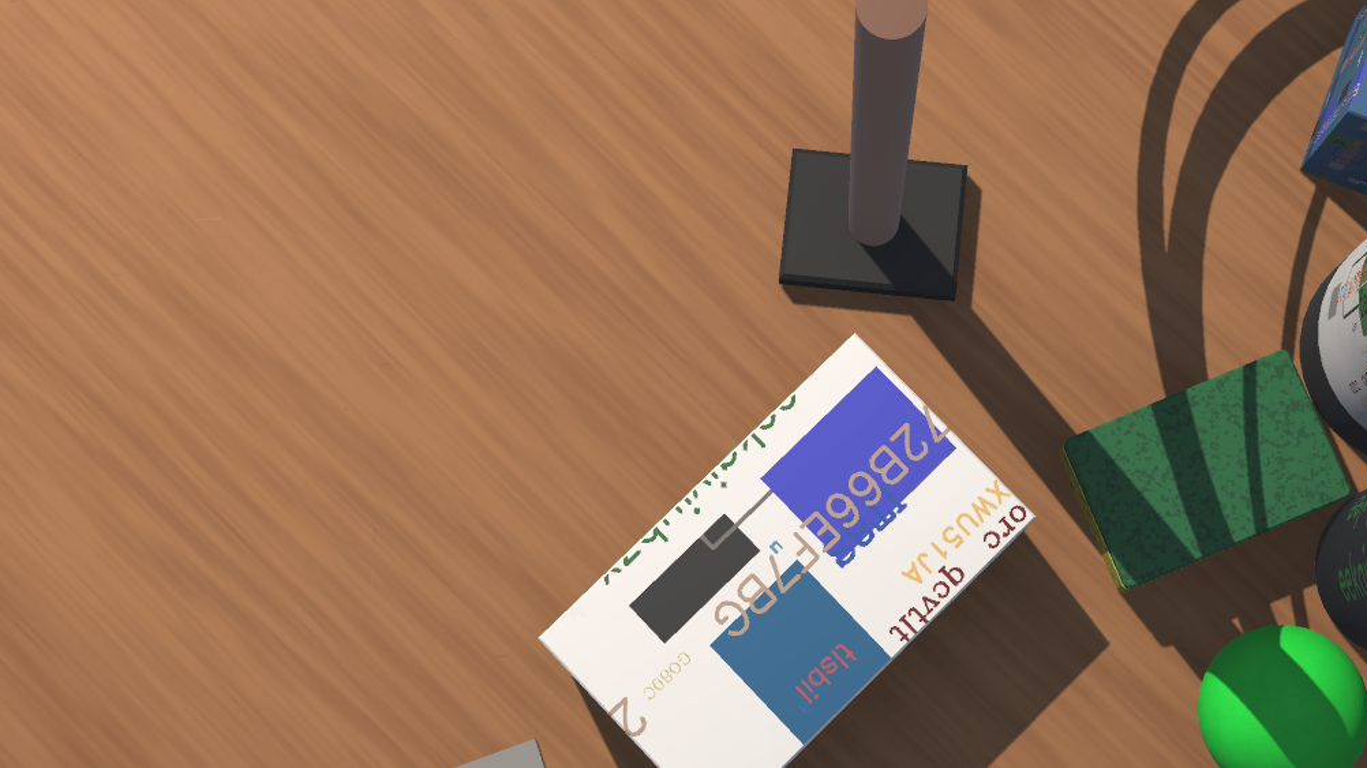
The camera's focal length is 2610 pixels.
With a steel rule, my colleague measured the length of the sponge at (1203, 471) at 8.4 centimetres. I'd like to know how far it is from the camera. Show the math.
Actual span = 8.4 cm (given)
Endpoints: (1087, 519), (1319, 421)
Span in the image = sqrt((1319 - 1087)**2 + (519 - 421)**2) = 252 px
Distance = focal length * actual span / span in the image = 2610 * 8.4 / 252 = 87.0 cm
